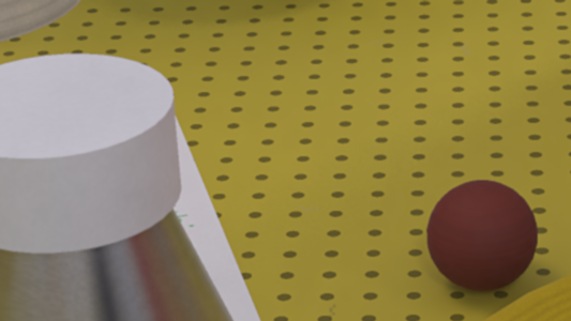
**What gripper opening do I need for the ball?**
25 mm.

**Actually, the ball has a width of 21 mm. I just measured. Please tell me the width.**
21 mm.

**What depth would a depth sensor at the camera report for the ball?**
412 mm.

